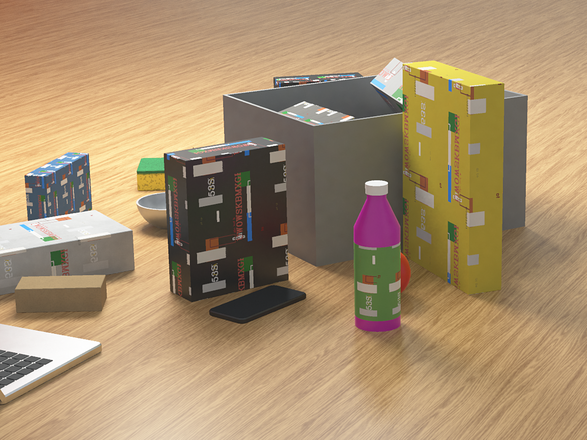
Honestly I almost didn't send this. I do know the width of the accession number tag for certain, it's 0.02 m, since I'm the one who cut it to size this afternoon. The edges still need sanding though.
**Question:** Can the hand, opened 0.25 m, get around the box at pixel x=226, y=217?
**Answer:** Yes

